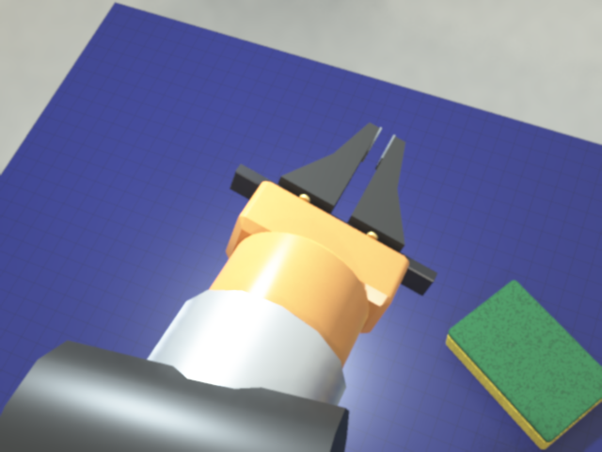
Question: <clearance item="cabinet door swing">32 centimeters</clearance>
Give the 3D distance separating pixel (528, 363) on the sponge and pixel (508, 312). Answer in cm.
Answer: About 4 centimeters.

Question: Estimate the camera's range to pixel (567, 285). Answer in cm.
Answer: The camera is 63 centimeters from pixel (567, 285).

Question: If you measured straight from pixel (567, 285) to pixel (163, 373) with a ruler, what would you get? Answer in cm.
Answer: That's roughly 42 centimeters.

